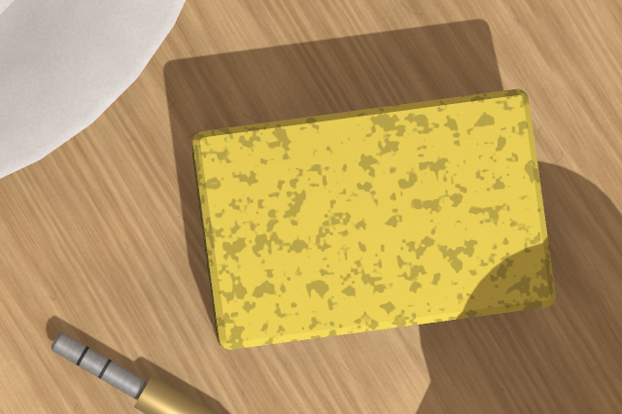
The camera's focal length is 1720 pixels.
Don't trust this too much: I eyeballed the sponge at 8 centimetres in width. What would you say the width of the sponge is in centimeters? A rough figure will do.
6
